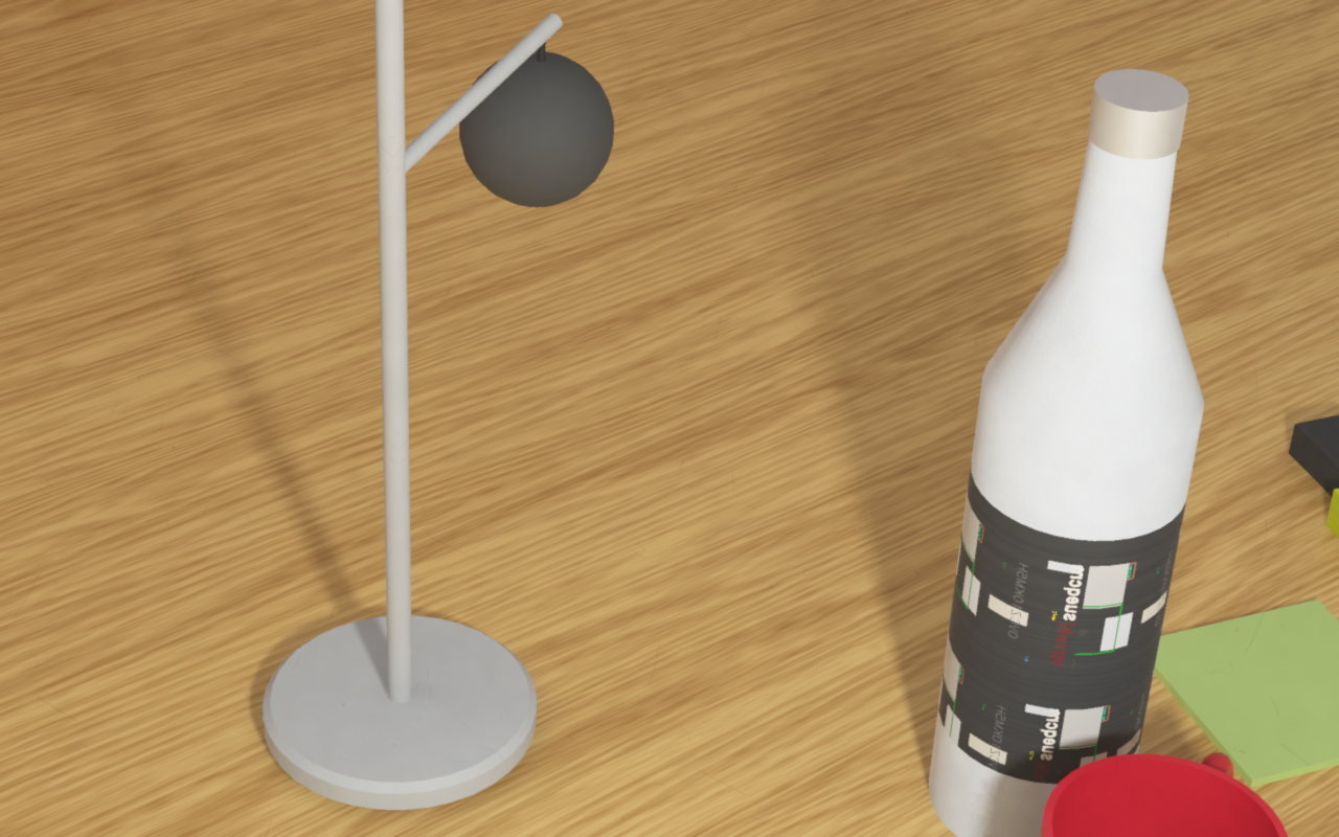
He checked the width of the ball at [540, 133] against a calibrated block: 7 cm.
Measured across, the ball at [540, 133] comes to 7 cm.
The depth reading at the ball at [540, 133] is 118 cm.
